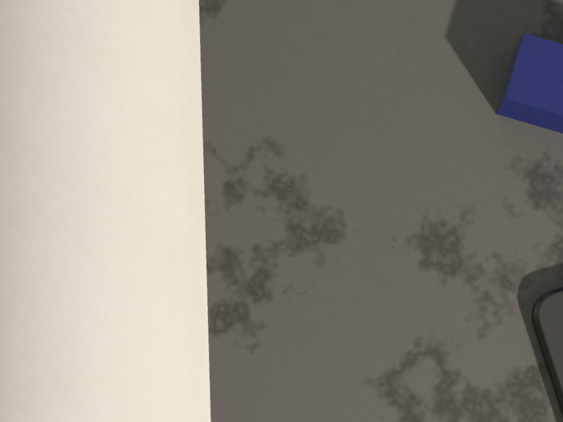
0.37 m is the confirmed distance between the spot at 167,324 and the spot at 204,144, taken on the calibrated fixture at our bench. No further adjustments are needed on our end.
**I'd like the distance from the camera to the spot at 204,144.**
The depth is 0.75 m.

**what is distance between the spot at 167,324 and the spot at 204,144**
0.37 m

